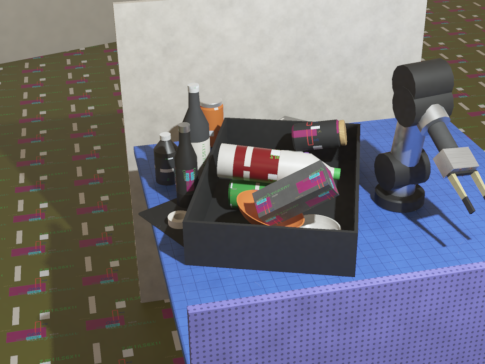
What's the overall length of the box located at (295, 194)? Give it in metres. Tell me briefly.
close to 0.19 metres

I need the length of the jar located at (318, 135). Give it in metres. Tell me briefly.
Around 0.15 metres long.

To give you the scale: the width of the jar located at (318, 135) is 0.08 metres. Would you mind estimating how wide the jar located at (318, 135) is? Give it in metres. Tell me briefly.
Using the given value, 0.08 metres.

